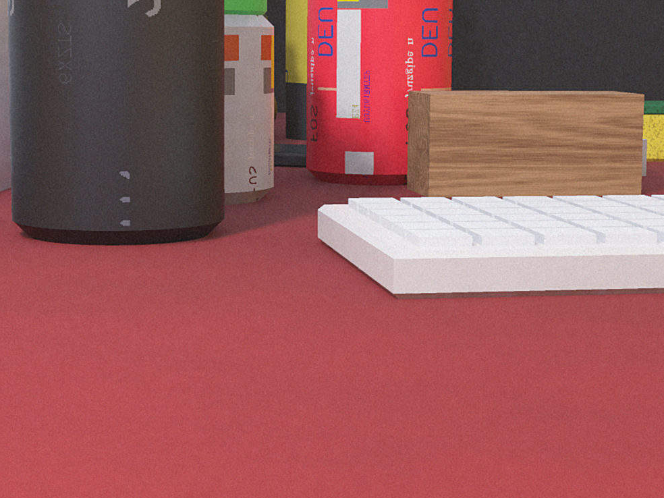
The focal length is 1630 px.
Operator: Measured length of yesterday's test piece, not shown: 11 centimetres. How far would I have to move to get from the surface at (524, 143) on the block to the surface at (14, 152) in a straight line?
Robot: About 26.6 centimetres
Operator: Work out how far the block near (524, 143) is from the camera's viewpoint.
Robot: About 76.1 centimetres
